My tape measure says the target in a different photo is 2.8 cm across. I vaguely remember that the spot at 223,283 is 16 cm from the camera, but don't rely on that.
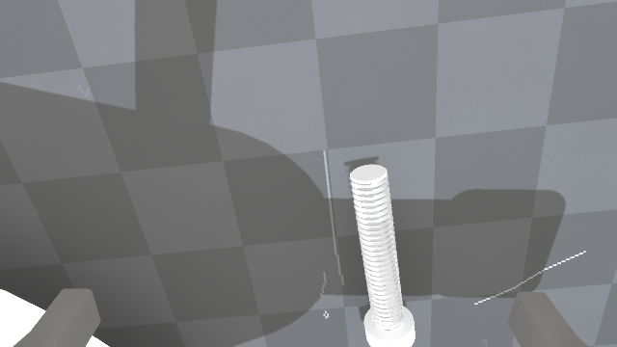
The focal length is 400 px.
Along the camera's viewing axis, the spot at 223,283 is 13 cm out.
